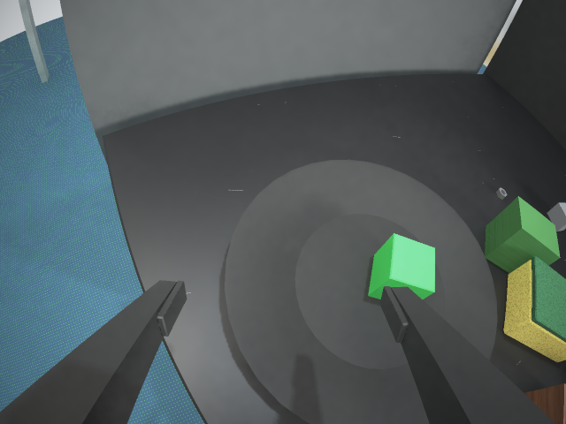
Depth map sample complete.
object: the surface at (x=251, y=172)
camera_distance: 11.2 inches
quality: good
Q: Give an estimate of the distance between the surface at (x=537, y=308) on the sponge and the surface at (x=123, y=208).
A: 15.7 inches
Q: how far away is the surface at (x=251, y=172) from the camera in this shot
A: 11.2 inches
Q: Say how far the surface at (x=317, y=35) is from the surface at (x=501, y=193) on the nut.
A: 14 inches
